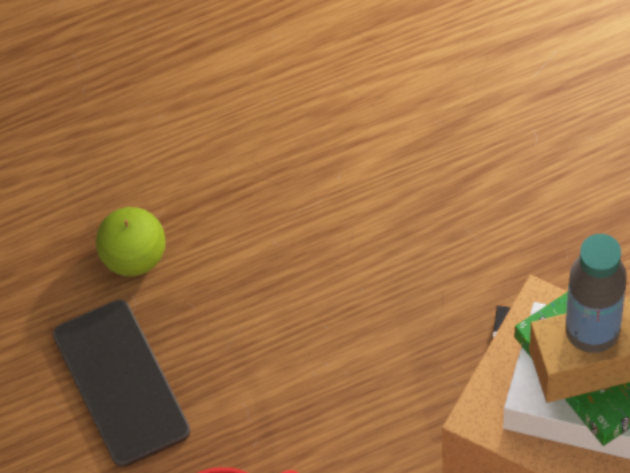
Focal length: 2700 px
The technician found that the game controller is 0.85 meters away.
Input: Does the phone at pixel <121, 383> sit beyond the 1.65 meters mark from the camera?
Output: yep
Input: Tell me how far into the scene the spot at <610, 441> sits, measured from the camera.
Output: Approximately 2.11 meters.
